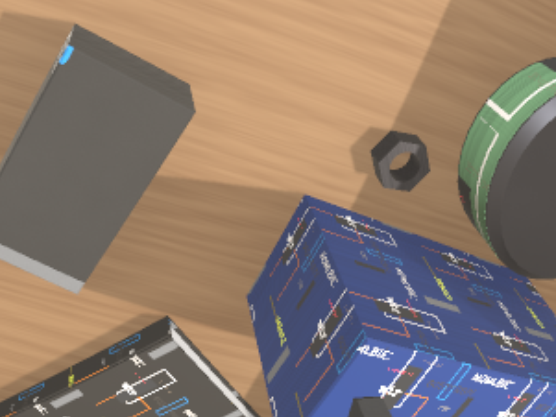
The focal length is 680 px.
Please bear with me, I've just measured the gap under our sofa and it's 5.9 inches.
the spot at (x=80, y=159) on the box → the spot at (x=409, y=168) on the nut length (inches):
4.9
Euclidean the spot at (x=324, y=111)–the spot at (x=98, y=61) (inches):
3.5
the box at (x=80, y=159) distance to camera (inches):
8.2
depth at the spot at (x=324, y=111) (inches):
9.7
